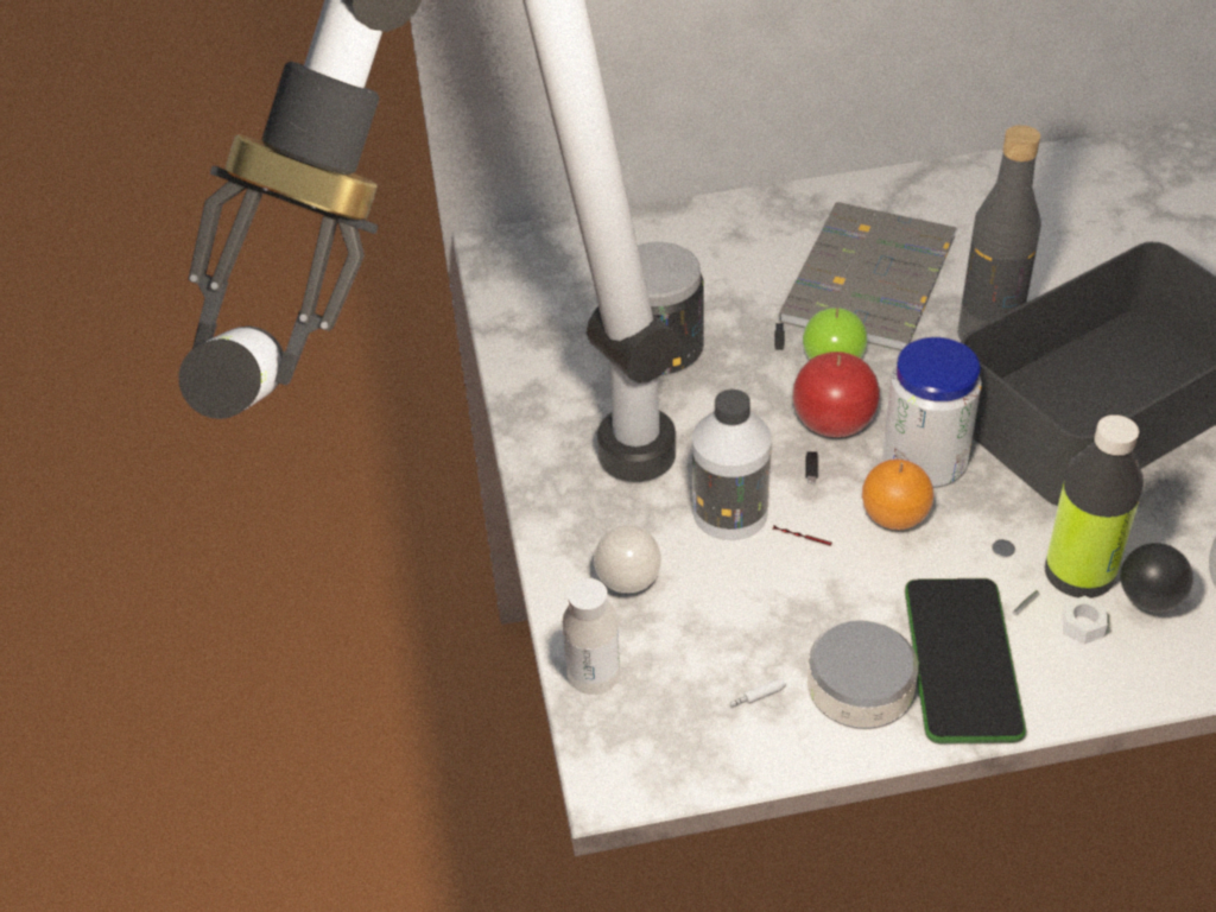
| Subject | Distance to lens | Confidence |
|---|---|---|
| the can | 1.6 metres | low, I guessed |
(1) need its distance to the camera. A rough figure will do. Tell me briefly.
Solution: 1.2 metres or so.
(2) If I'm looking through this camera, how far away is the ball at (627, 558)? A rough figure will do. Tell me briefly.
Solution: Roughly 1.3 metres.
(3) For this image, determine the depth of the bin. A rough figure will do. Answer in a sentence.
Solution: It's about 1.5 metres away.
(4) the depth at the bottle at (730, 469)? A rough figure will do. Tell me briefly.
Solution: Approximately 1.3 metres.
